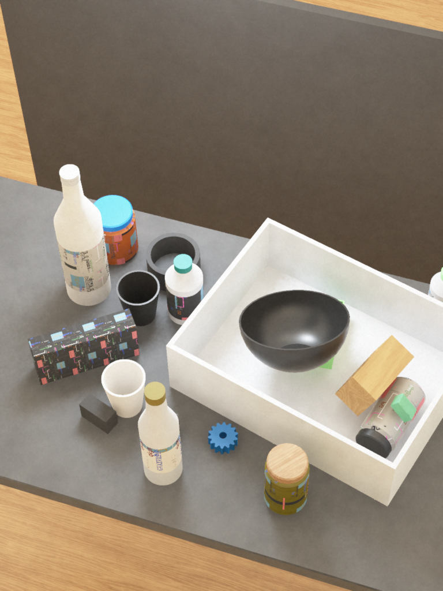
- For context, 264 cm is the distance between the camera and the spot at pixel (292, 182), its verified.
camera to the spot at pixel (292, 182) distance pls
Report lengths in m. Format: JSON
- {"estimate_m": 2.64}
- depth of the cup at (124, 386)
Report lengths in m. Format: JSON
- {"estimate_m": 2.04}
